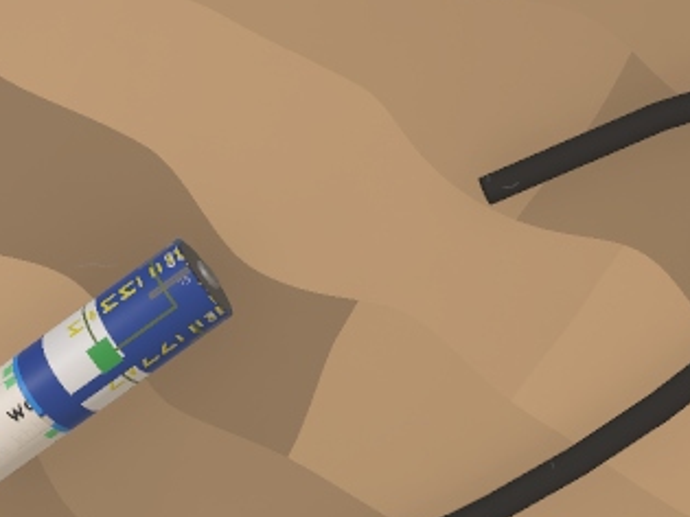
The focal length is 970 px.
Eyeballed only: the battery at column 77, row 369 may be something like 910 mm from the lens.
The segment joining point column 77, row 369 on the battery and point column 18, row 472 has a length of 41 mm.
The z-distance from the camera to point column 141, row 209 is 222 mm.
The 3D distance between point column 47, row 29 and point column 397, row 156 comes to 87 mm.
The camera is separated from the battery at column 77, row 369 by 204 mm.
